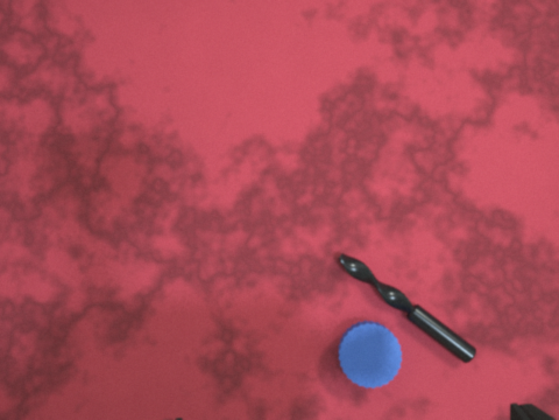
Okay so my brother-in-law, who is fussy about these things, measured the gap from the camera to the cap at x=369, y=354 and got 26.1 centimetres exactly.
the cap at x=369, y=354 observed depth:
26.1 centimetres.
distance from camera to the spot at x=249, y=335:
28.5 centimetres.
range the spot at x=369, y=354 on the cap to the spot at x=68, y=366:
17.5 centimetres.
